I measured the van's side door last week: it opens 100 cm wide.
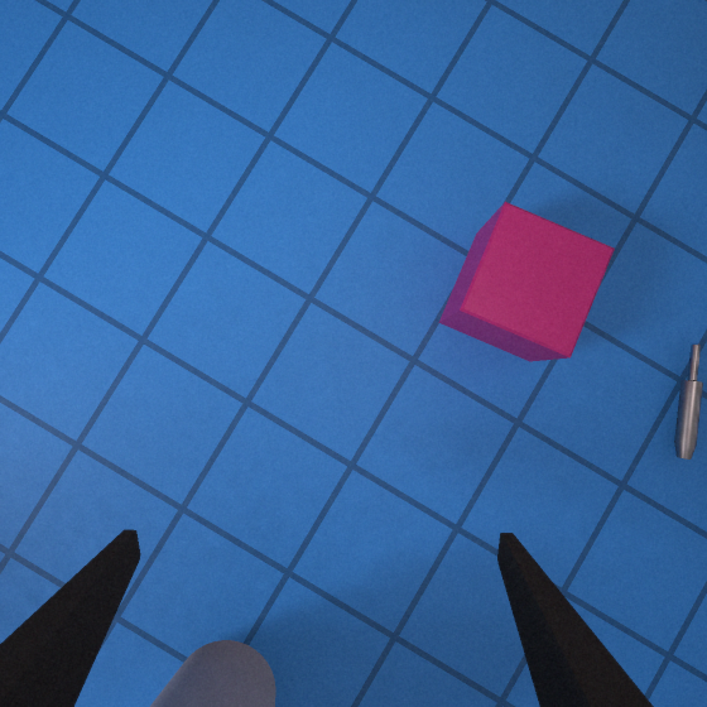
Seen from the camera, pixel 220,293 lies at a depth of 25 cm.
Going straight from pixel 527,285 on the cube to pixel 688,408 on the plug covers 11 cm.
